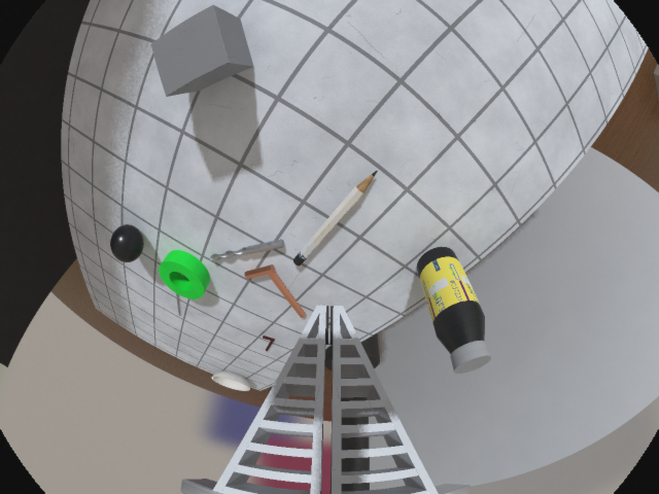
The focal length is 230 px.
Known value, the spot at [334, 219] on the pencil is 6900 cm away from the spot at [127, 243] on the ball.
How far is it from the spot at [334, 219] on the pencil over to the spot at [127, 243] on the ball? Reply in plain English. 6900 cm can't be right. It looks like about 21.5 cm.
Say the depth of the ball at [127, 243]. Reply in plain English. It's about 18 cm away.
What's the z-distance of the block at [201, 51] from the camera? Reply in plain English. The block at [201, 51] sits about 8.1 cm away.
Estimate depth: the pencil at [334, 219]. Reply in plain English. Approximately 18.4 cm.
